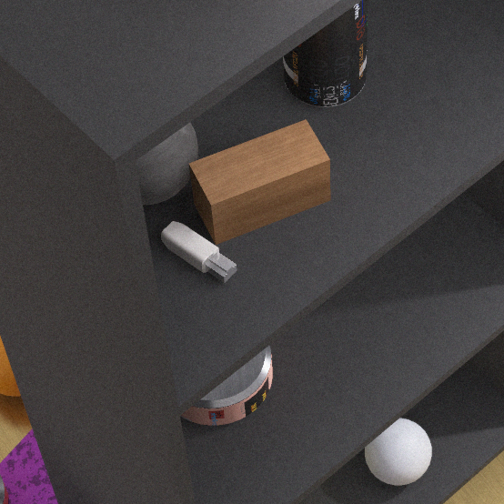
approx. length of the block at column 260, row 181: 84 mm
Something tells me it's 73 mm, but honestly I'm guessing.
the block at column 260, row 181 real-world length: 84 mm
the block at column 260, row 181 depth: 948 mm
